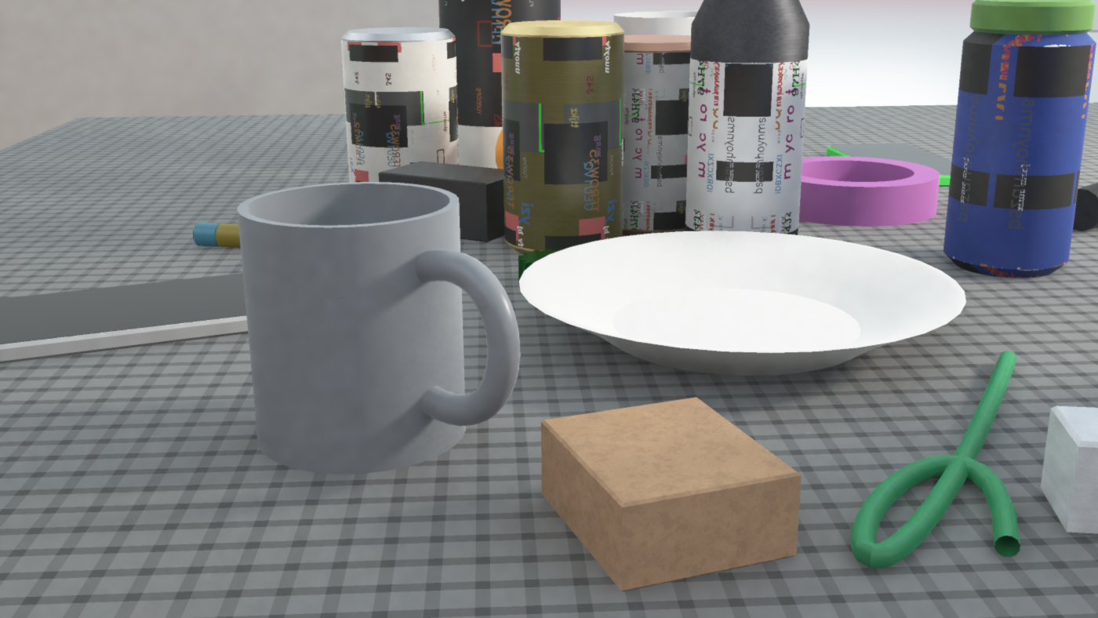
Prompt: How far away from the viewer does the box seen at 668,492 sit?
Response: 30.2 cm

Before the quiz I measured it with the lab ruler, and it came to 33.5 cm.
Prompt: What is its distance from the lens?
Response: 33.5 cm

